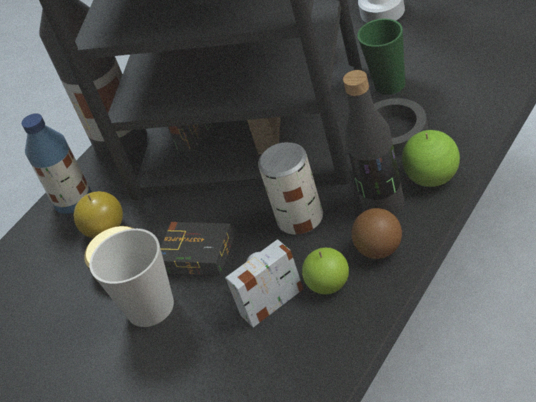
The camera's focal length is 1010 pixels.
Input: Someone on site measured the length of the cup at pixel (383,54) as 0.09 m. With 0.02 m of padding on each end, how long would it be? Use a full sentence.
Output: It works out to 0.13 m.
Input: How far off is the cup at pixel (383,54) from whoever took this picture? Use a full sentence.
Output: The z-distance from the camera to the cup at pixel (383,54) is 1.18 m.
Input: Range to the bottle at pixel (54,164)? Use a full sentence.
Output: The depth at the bottle at pixel (54,164) is 1.13 m.
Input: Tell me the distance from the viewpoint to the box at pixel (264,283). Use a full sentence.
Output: Seen from the camera, the box at pixel (264,283) lies at a depth of 0.99 m.
